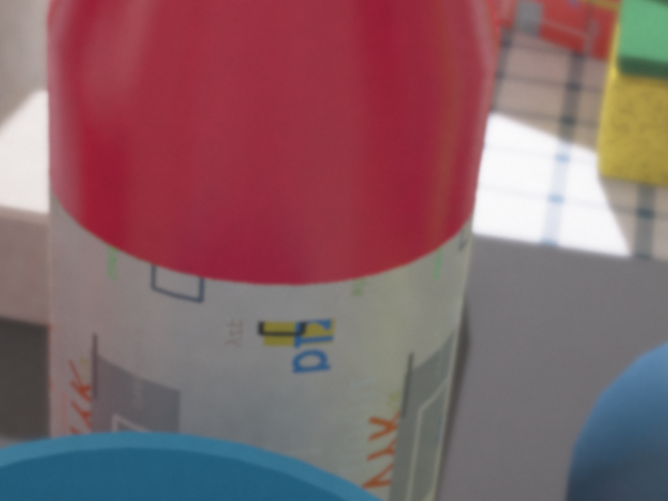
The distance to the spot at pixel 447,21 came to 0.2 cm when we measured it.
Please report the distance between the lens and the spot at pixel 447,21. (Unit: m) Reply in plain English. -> Roughly 0.2 metres. The 0.2 cm figure must have the wrong number or unit.
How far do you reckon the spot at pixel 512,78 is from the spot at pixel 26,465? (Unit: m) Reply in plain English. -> Roughly 0.36 metres.
